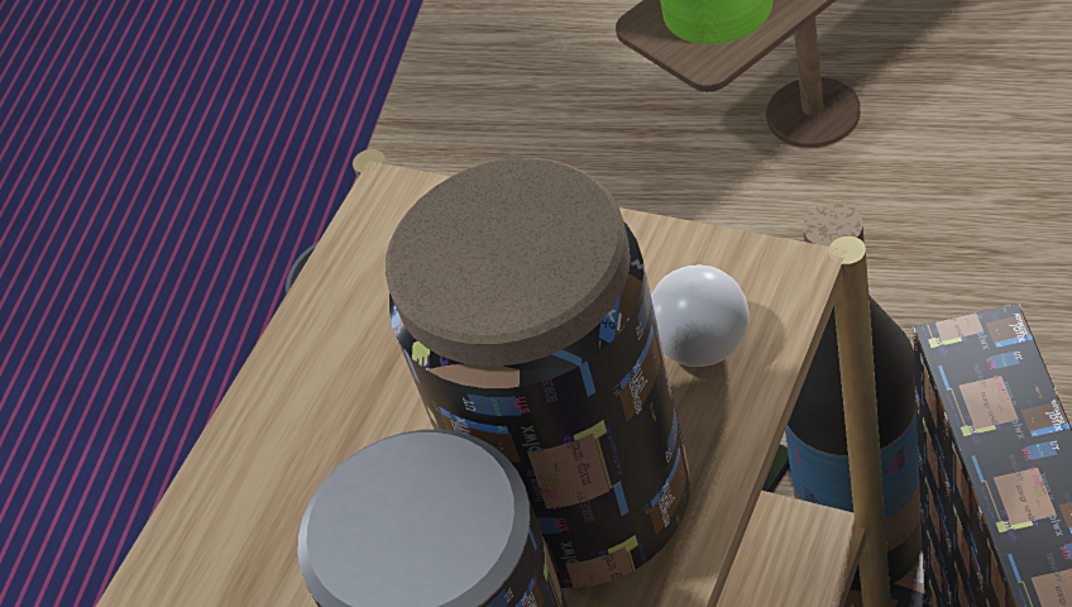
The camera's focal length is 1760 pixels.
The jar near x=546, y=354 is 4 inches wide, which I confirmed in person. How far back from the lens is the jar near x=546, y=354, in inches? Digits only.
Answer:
27
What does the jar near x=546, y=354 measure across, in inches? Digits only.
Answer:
4
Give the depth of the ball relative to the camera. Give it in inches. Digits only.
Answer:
33
